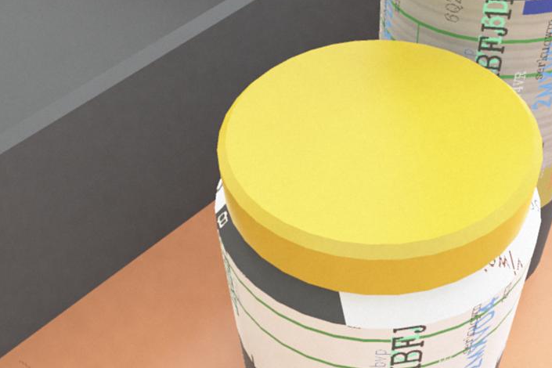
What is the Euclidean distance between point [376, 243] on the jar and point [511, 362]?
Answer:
~0.122 m
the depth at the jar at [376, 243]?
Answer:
~0.132 m
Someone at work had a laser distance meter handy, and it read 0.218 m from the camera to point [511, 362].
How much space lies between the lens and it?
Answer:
0.218 m
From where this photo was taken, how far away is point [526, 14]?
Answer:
~0.159 m
